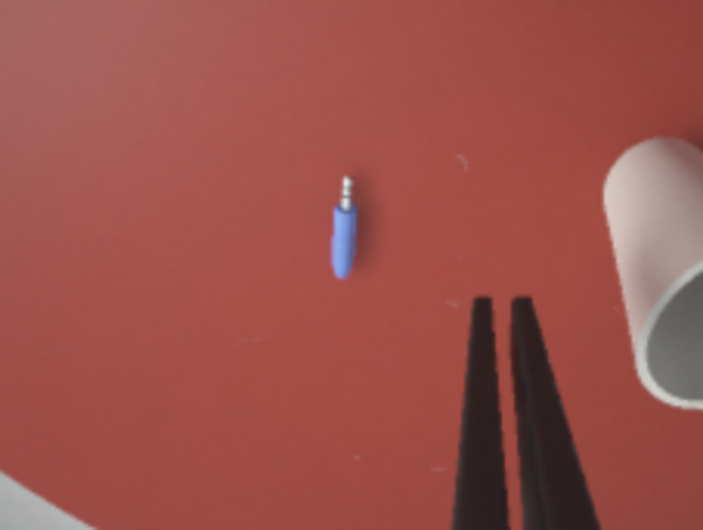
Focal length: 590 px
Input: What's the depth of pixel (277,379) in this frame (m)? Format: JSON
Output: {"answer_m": 0.299}
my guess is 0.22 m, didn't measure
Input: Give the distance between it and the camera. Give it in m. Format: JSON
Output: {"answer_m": 0.299}
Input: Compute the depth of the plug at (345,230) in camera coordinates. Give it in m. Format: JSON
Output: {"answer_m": 0.229}
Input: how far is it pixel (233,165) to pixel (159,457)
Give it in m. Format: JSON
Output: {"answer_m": 0.229}
